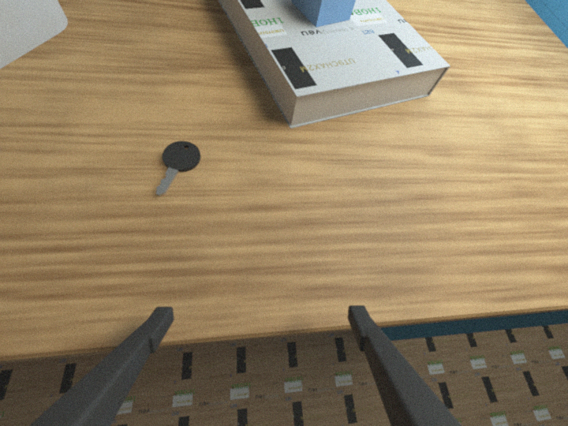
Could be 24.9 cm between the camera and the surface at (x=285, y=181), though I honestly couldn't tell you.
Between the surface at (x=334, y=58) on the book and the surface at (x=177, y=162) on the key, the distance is 15.7 cm.
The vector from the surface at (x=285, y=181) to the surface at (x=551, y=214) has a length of 22.4 cm.
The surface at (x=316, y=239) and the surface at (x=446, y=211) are 11.1 cm apart.
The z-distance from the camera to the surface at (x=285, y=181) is 21 cm.
